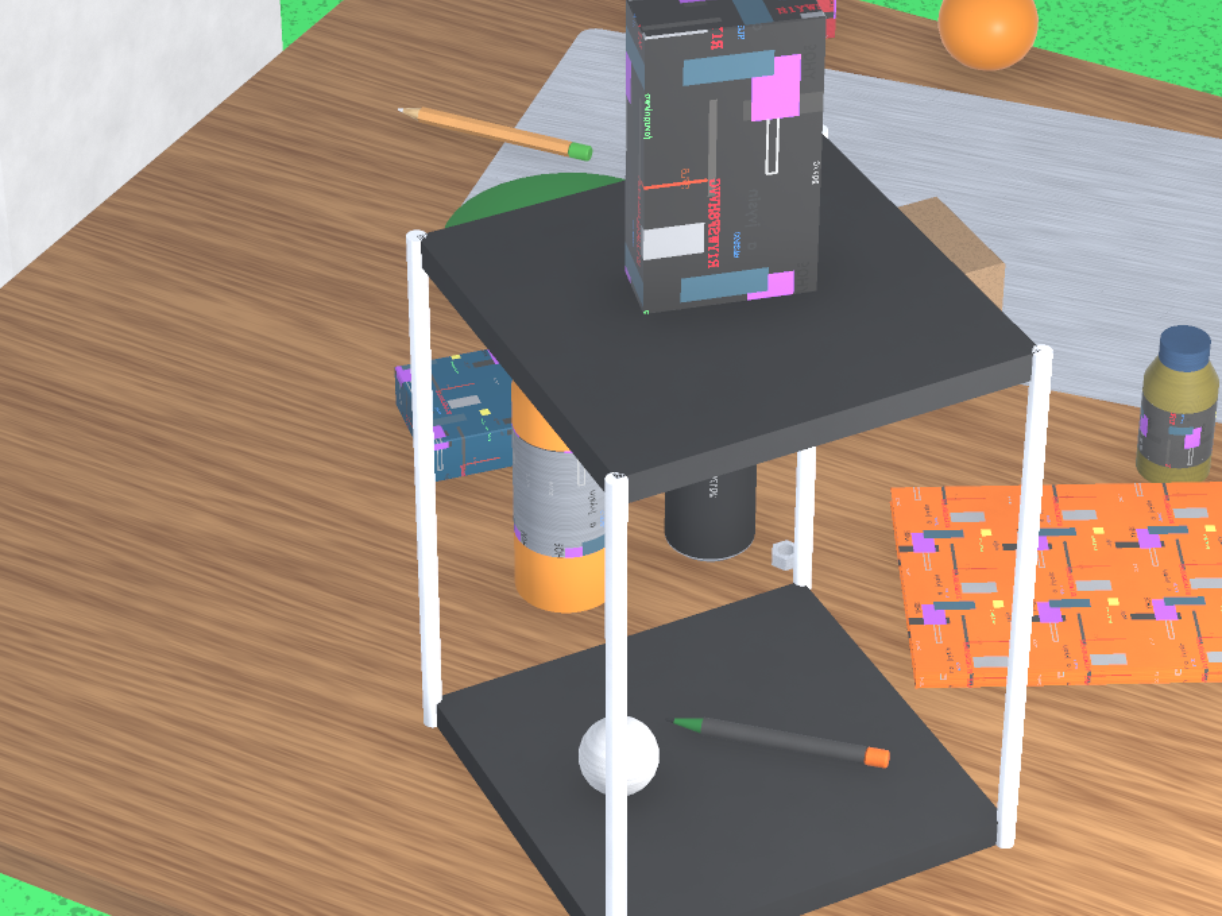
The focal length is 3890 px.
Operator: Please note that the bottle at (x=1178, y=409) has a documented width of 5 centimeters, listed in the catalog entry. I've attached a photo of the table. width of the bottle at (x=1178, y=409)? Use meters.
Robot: 0.05
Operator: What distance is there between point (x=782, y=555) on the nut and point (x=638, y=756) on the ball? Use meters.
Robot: 0.27
